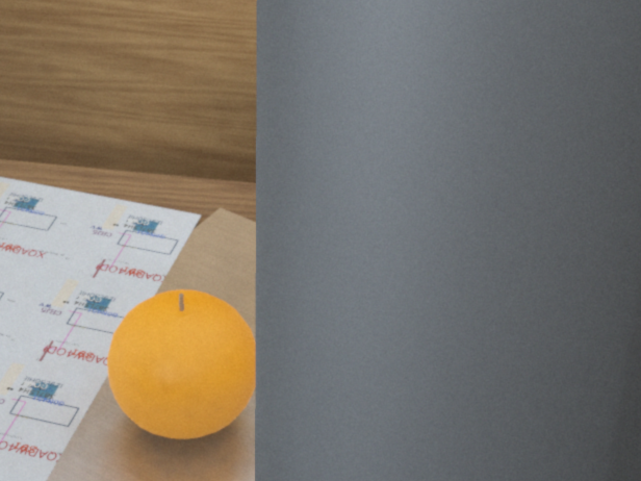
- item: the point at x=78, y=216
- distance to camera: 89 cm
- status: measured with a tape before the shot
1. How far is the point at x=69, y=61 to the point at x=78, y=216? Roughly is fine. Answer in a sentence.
The straight-line distance between the point at x=69, y=61 and the point at x=78, y=216 is 18 cm.
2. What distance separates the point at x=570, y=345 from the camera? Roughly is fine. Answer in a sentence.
The distance from the camera to the point at x=570, y=345 is 21 cm.
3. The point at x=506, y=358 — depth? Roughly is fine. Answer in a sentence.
The z-distance from the camera to the point at x=506, y=358 is 21 cm.
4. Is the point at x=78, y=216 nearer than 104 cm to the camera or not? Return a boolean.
True
